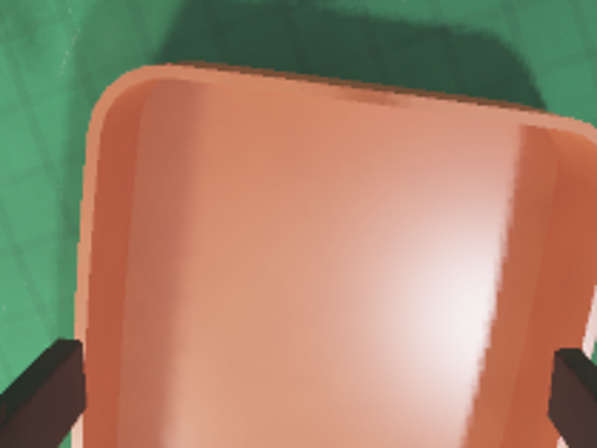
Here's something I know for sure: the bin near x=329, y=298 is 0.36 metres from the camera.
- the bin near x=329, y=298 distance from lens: 0.36 metres
